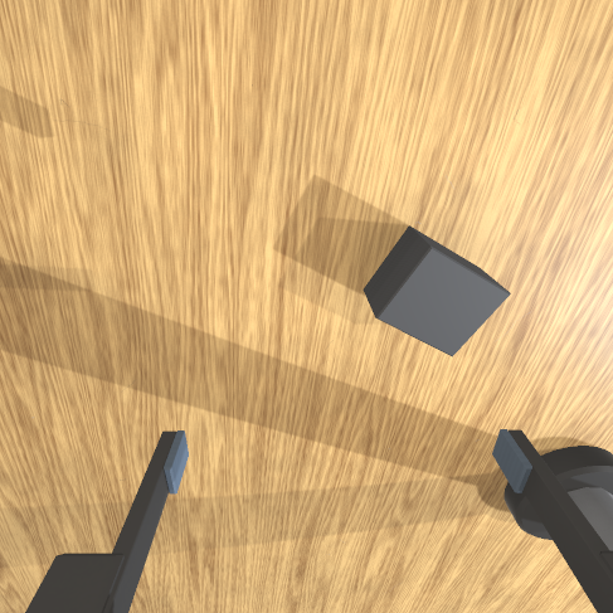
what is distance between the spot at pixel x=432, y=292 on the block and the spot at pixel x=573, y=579 40.9 cm
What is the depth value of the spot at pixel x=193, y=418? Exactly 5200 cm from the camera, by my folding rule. It looks closer to 24.7 cm, so I'd double-check that 5200 cm.
